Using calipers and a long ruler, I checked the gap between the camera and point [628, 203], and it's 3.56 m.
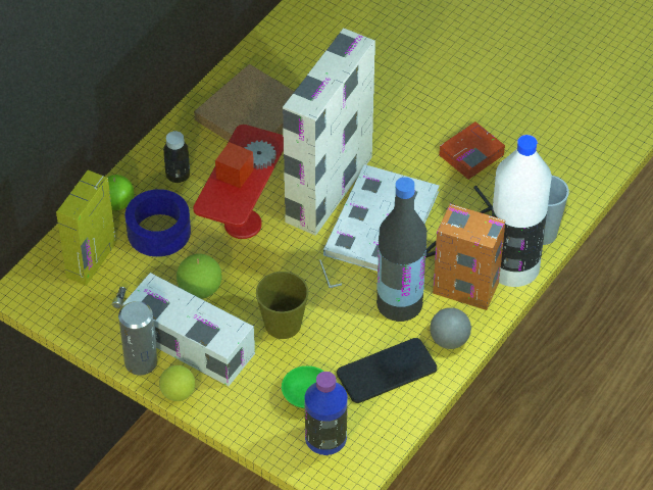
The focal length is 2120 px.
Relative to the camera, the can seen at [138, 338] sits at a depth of 2.46 m.
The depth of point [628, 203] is 3.56 m.
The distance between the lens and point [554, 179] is 2.61 m.
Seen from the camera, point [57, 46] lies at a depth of 2.57 m.
